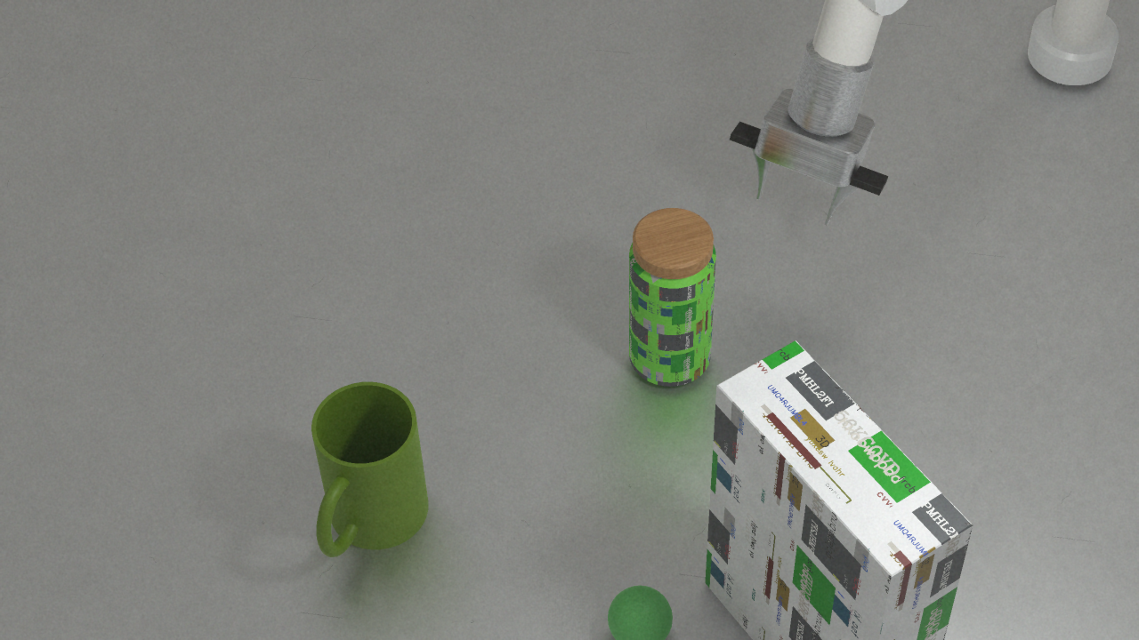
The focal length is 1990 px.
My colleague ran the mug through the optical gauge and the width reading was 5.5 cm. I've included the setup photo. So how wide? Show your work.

Real size = 5.5 cm, as given
So the width is 5.5 cm.
